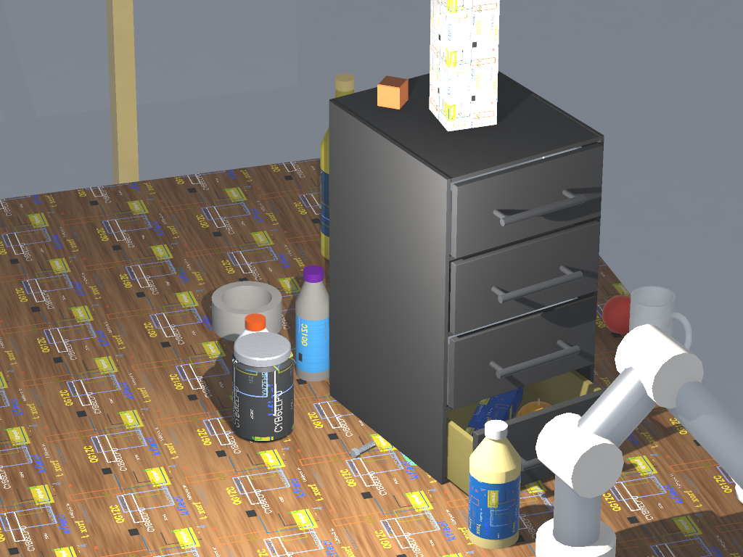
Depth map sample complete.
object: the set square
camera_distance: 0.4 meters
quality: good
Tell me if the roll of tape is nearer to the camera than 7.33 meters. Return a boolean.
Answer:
true
